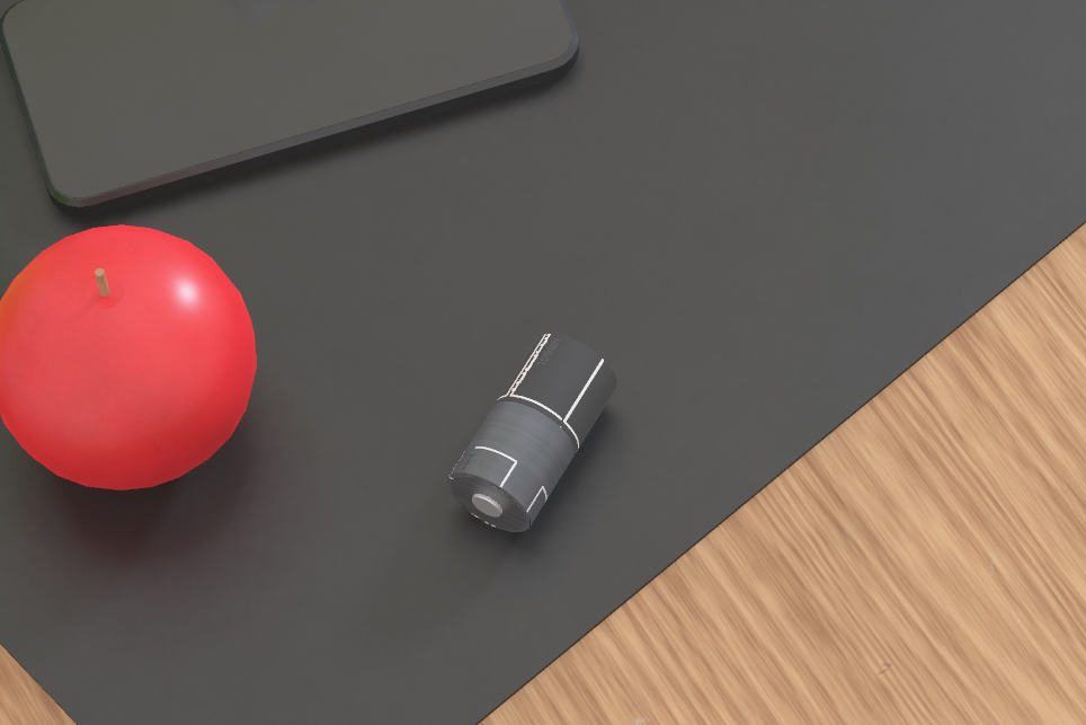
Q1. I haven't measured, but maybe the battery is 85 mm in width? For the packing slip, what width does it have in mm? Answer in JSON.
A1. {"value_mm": 26}

